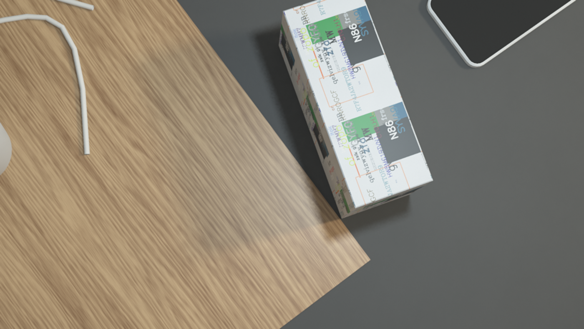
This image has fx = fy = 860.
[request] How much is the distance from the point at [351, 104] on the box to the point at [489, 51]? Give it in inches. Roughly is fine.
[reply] Approx. 7 inches
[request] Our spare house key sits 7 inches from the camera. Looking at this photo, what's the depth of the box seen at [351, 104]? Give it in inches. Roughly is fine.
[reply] Approx. 26 inches
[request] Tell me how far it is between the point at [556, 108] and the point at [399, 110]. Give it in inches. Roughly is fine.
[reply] Approx. 7 inches
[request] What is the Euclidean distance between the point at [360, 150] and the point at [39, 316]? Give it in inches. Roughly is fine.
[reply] Approx. 12 inches
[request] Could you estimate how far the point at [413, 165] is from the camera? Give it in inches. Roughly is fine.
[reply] Approx. 26 inches
